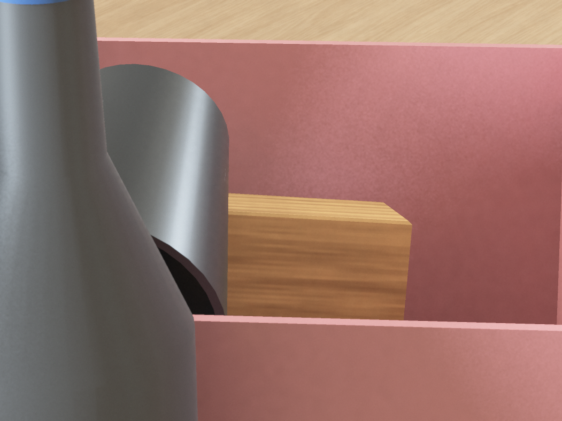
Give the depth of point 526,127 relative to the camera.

roughly 92 centimetres

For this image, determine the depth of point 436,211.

roughly 93.7 centimetres

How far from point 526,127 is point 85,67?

roughly 35.1 centimetres

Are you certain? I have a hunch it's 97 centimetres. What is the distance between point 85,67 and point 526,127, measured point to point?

roughly 35.1 centimetres

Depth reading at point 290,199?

roughly 84.1 centimetres

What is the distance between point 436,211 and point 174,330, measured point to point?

roughly 32.7 centimetres

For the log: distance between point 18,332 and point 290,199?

roughly 24.9 centimetres

